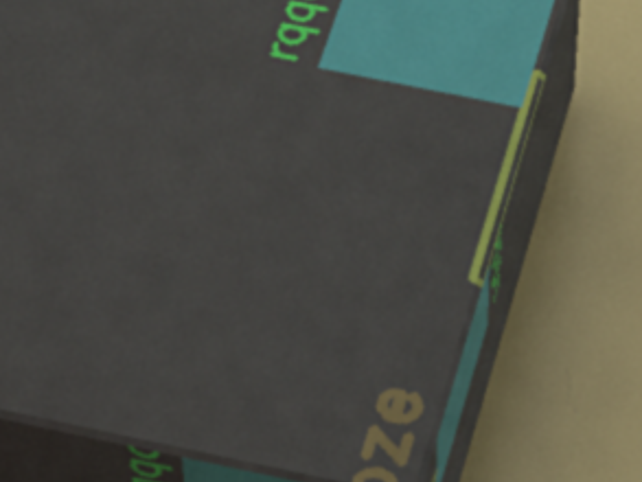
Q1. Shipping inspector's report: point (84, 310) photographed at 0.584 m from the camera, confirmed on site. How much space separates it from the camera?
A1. 0.584 m.

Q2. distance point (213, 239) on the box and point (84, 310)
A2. Roughly 0.026 m.

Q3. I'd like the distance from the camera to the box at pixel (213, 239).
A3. Roughly 0.592 m.

